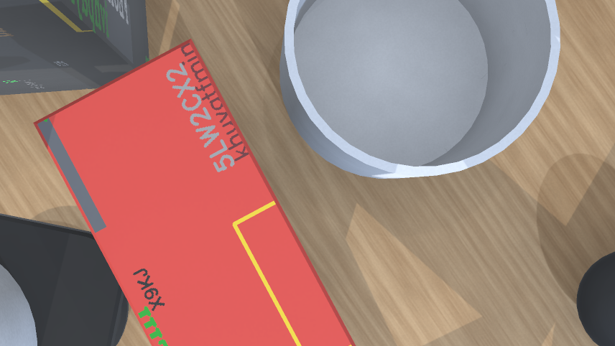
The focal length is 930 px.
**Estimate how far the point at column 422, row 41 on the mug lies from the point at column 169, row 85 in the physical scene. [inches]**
8 in

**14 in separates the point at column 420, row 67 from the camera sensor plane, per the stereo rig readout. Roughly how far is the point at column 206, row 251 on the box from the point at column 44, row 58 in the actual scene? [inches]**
4.5 in

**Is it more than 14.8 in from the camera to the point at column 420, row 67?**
no

